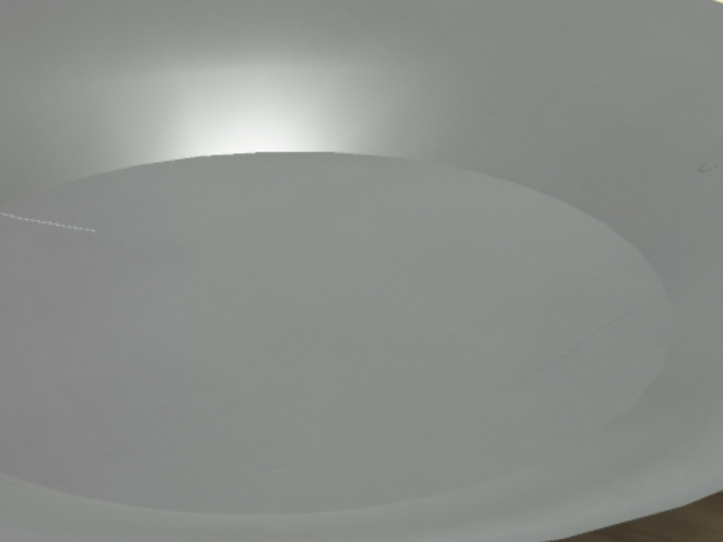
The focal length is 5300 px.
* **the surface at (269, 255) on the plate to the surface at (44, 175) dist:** 0.037 m
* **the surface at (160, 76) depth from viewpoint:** 0.691 m
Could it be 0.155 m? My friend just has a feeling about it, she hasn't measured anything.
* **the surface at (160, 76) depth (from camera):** 0.691 m
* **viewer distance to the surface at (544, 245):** 0.658 m
